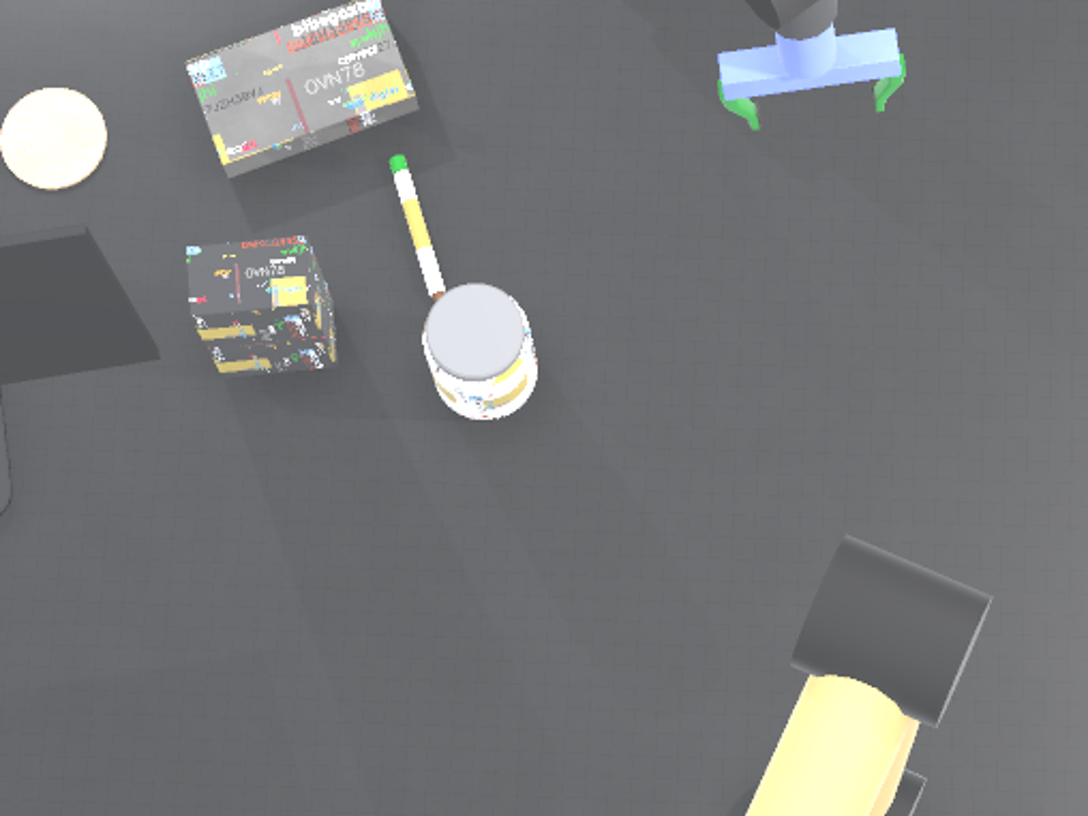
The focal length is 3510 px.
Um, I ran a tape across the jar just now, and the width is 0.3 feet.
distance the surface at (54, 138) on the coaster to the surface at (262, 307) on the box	1.2 feet
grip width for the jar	0.3 feet
